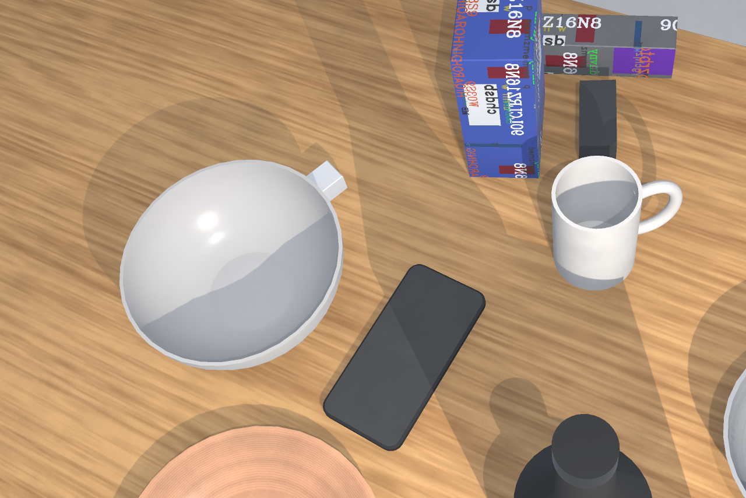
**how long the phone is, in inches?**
~6 inches

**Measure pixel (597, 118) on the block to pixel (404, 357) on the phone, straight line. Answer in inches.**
~10.5 inches

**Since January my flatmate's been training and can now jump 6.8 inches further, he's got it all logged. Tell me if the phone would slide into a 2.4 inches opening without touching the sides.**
No

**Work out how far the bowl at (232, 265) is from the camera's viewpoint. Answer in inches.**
~34 inches

